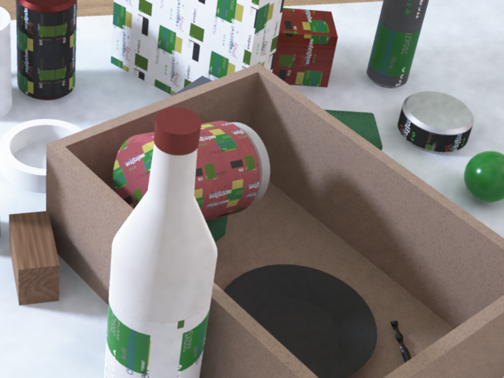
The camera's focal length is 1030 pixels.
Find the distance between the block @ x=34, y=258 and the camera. 916 millimeters
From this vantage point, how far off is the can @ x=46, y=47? 1129 millimeters
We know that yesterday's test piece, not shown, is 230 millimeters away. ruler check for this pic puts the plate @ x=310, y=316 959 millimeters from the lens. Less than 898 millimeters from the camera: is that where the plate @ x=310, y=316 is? No
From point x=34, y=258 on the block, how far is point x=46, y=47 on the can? 305 millimeters
